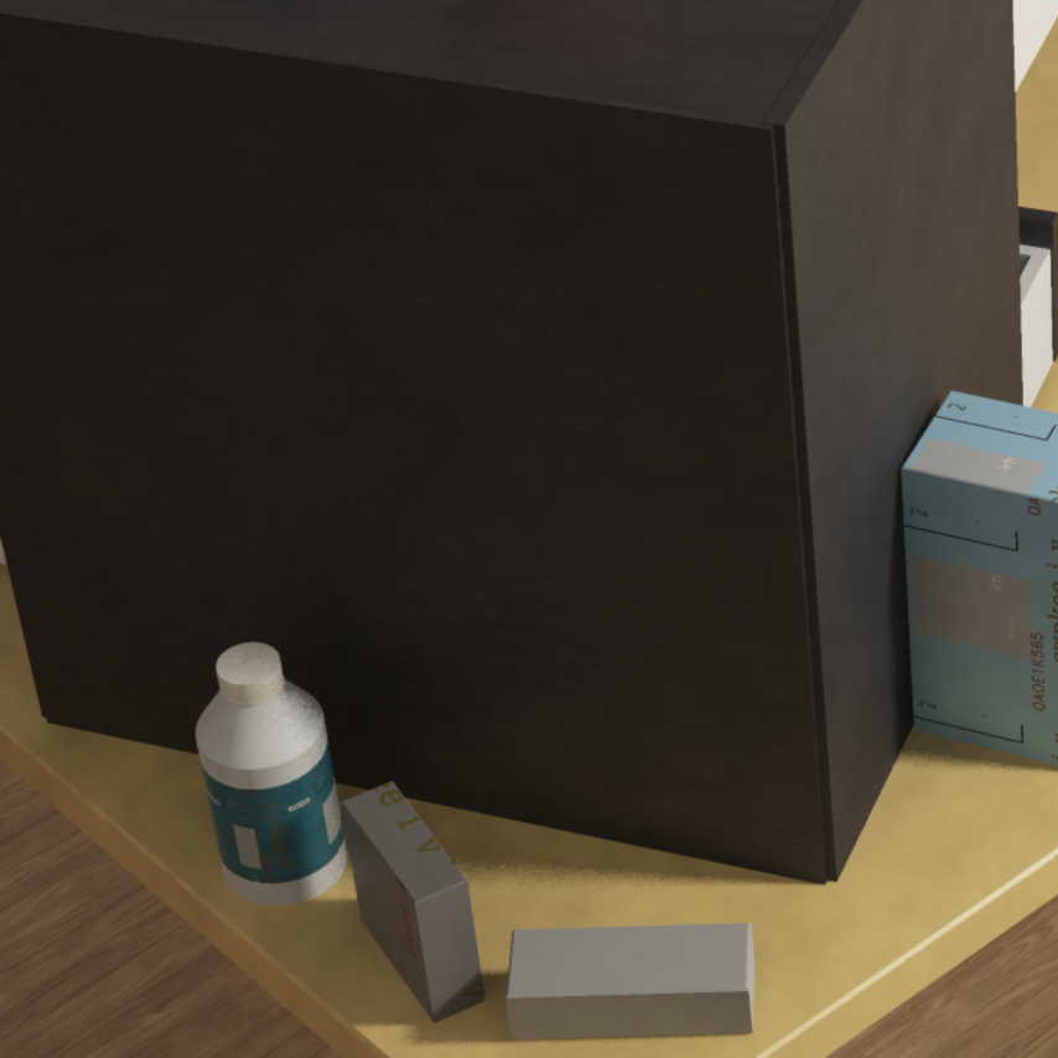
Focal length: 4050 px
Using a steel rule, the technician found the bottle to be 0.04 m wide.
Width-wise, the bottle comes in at 0.04 m.
